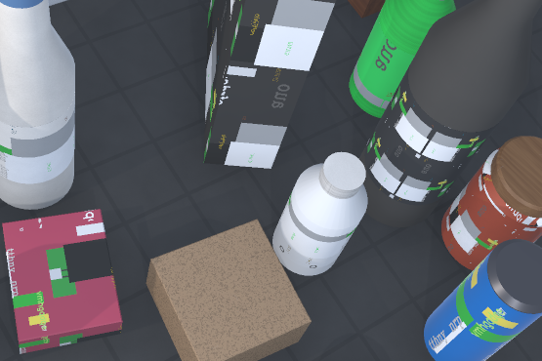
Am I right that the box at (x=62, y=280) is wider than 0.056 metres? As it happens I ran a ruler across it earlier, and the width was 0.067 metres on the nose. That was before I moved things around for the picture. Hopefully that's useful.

Yes

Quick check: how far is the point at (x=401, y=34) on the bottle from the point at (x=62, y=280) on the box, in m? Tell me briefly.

Straight line: 0.314 metres.

